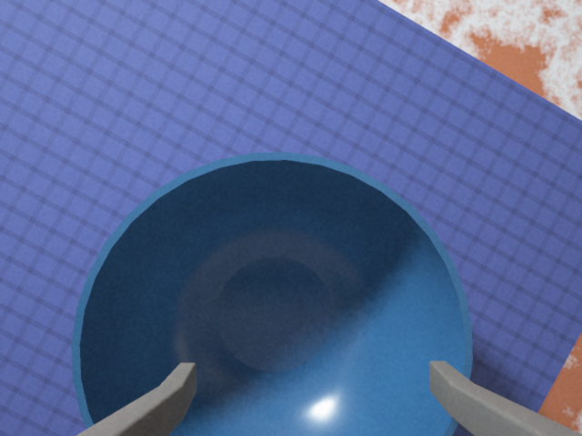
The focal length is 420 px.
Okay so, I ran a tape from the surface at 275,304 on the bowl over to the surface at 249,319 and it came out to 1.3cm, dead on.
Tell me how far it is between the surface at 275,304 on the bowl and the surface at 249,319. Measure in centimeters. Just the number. 1.3
